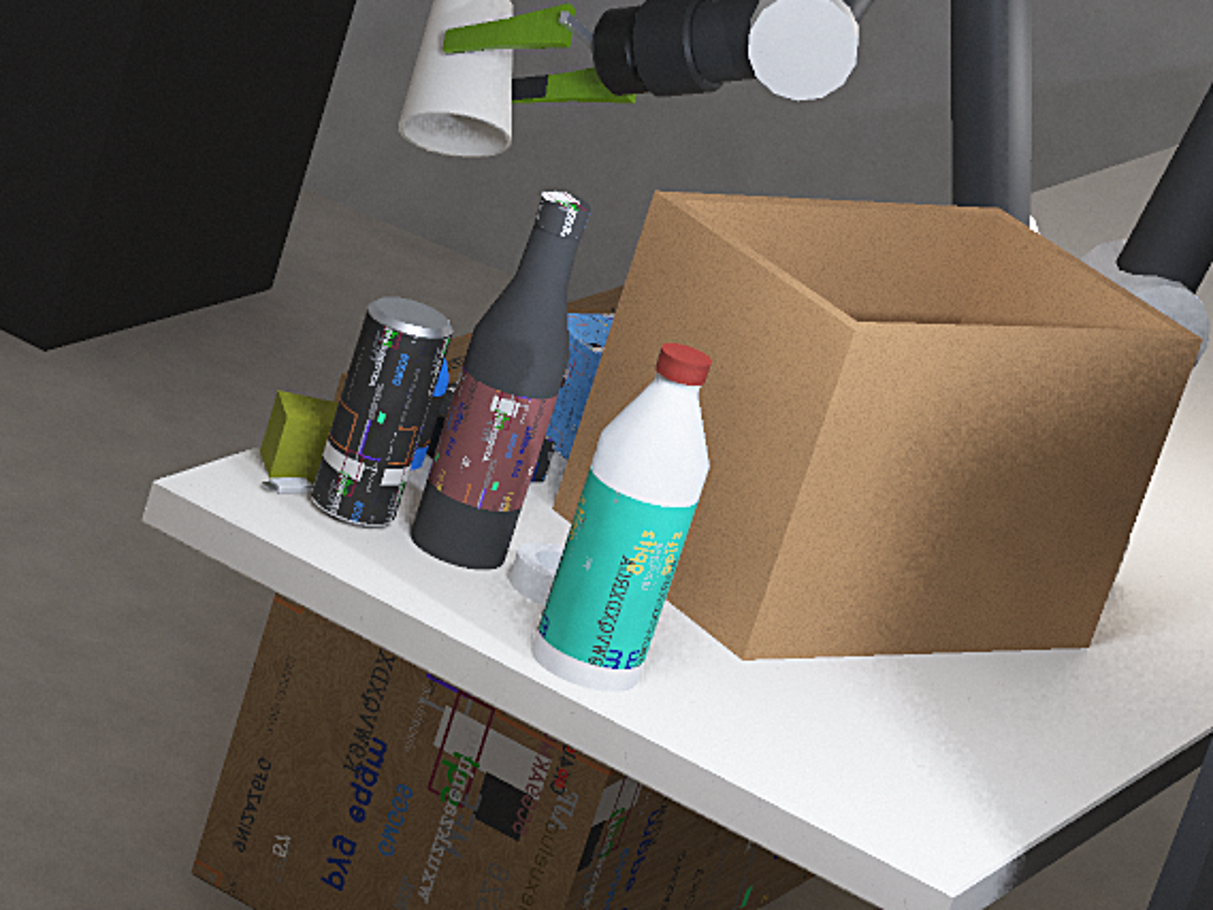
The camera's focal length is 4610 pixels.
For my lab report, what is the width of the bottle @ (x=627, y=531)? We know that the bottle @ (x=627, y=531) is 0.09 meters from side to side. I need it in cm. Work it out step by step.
True span = 9.0 cm (from the question)
Answer: 9.0 cm
